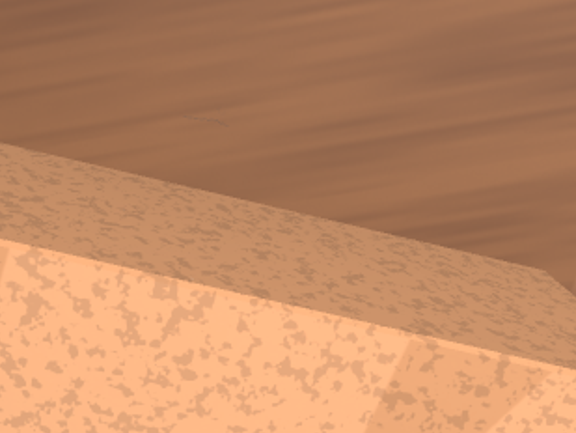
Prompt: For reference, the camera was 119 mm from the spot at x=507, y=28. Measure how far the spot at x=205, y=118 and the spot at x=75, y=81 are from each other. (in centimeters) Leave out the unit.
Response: 2.1

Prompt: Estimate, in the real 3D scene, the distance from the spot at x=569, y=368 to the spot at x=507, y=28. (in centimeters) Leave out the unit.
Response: 5.4

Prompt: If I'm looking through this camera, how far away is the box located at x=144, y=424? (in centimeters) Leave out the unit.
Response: 8.5

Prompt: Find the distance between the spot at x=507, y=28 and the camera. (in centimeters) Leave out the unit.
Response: 11.9

